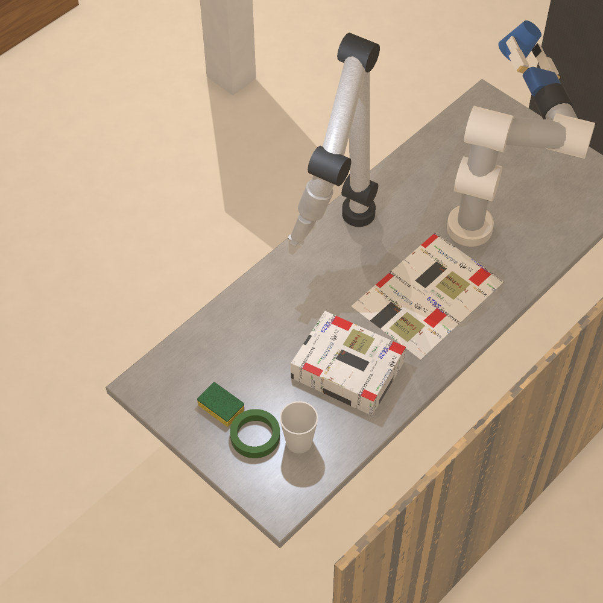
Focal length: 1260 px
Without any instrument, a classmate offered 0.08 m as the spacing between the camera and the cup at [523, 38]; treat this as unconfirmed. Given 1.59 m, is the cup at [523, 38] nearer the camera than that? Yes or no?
No.
